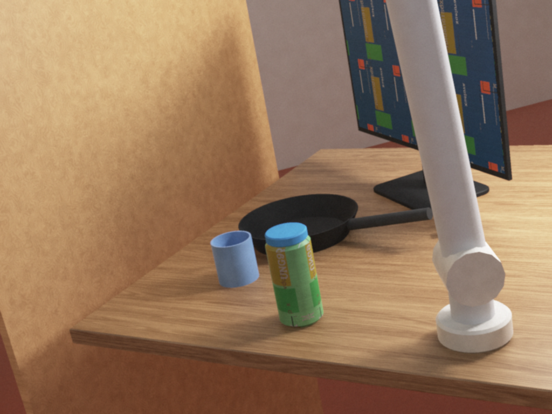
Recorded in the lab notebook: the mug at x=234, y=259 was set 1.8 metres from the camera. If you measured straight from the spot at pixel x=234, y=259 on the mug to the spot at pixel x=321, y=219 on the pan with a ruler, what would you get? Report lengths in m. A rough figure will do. A string stretched from the spot at pixel x=234, y=259 on the mug to the spot at pixel x=321, y=219 on the pan would measure 0.37 metres.
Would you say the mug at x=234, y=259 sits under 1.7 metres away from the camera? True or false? false
